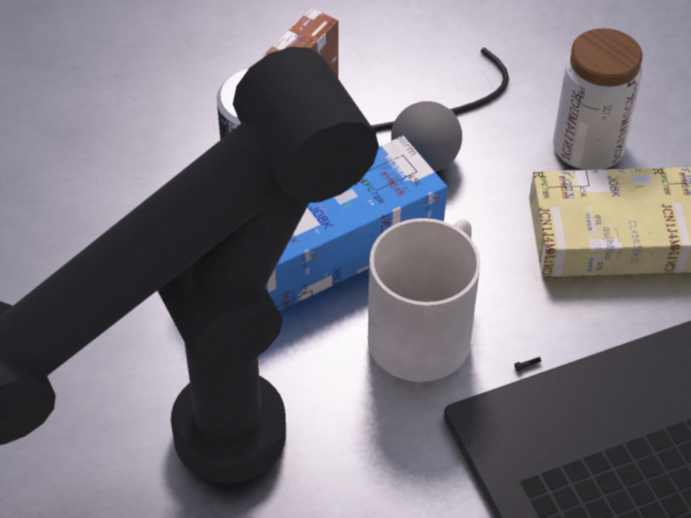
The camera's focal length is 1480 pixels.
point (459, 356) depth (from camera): 1243mm.
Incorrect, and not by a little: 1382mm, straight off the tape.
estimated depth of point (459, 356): 1382mm.
